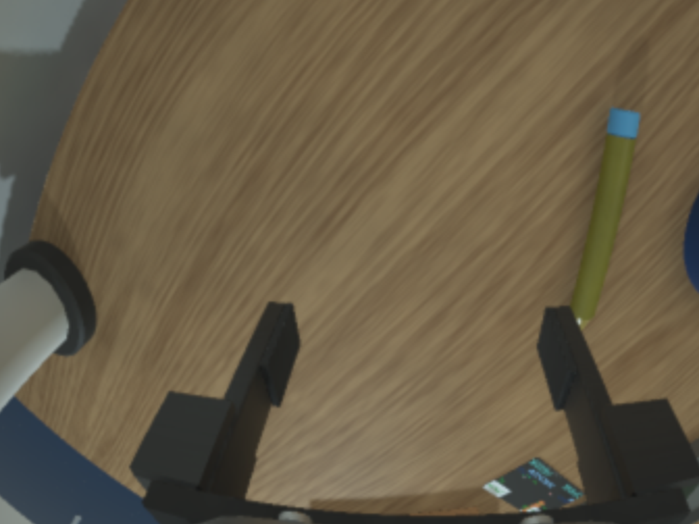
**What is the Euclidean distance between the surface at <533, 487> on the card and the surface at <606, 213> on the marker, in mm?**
243 millimetres or so.

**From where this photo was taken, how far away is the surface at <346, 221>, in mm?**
Looks like 226 millimetres.

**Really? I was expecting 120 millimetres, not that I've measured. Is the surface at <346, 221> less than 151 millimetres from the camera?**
No

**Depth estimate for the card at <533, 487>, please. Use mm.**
I'd estimate 300 millimetres.

